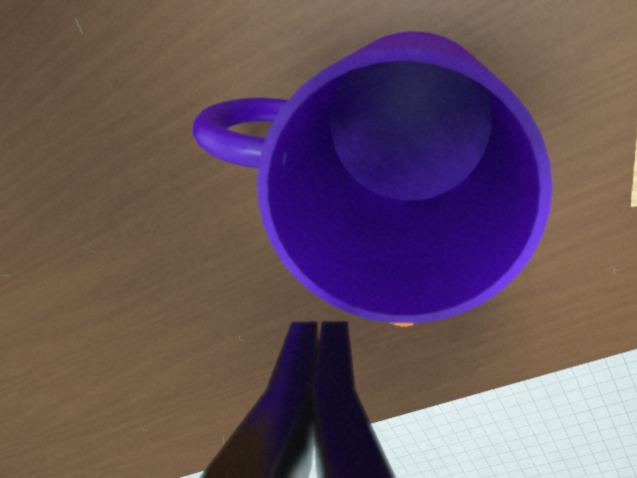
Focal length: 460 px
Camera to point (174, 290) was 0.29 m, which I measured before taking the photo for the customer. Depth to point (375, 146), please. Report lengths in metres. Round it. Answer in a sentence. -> The depth is 0.22 m.
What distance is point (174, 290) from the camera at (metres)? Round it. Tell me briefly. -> 0.29 m from the camera.
